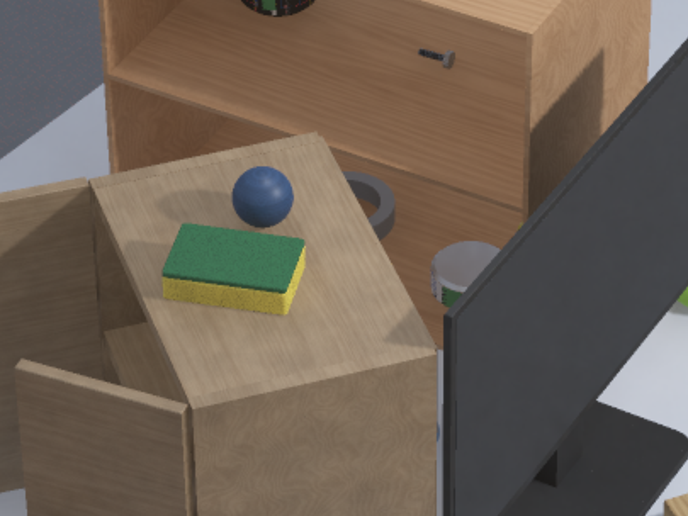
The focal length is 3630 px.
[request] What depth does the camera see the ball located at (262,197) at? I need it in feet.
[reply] Approx. 10.8 feet
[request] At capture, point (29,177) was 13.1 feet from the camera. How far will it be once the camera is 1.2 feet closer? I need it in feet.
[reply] 11.9 feet
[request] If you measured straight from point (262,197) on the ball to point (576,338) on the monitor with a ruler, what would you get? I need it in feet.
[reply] Approx. 1.2 feet
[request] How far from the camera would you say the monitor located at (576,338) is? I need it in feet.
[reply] Approx. 11.4 feet
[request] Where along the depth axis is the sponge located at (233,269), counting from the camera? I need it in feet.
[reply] Approx. 10.6 feet
